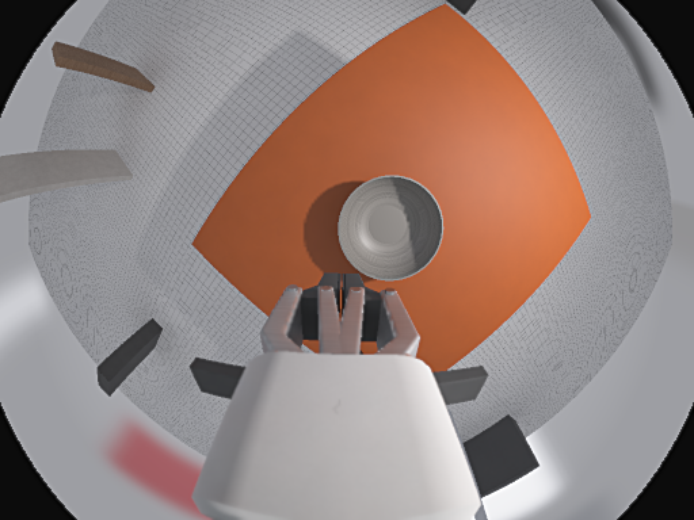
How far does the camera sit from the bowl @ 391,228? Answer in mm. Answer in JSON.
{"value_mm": 437}

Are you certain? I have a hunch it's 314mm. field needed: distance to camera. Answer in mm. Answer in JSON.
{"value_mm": 437}

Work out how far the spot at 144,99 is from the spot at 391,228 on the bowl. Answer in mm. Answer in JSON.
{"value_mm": 2028}

